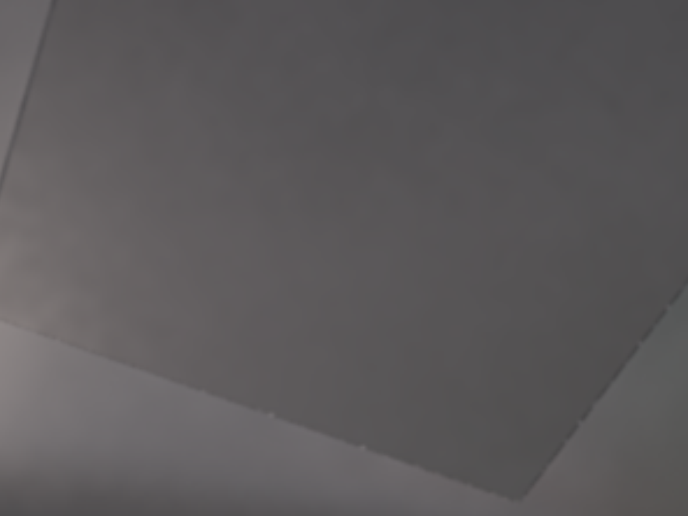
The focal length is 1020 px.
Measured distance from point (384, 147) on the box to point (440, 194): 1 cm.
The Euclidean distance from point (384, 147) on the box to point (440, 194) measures 1 cm.
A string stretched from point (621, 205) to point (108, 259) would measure 7 cm.
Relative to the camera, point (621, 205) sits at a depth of 13.5 cm.
